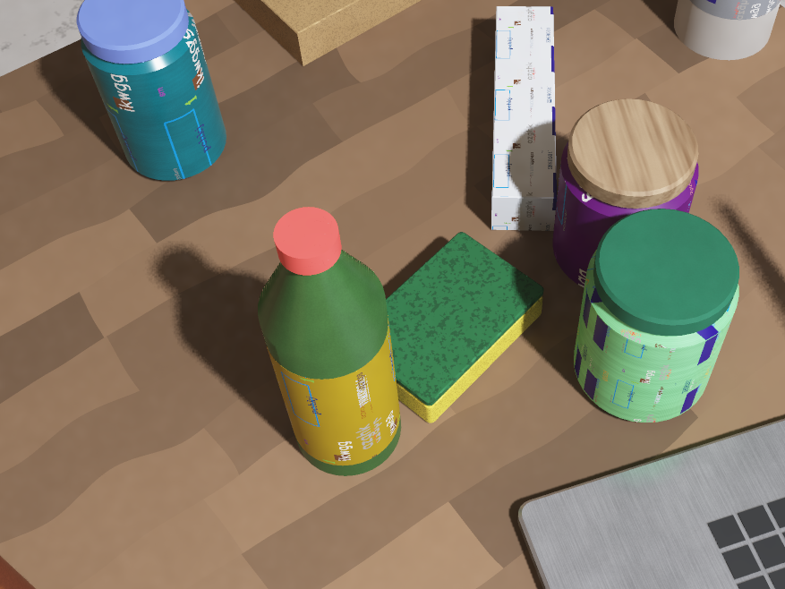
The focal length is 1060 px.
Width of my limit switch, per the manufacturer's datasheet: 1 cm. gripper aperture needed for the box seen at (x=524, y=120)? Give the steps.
Distance ≈ 74.4 cm
Endpoints: (494, 118), (554, 118)
Span in pixels = 554 - 494 = 60 px
Actual span = distance * span in pixels / focal length = 74.4 * 60 / 1060 = 4.2 cm
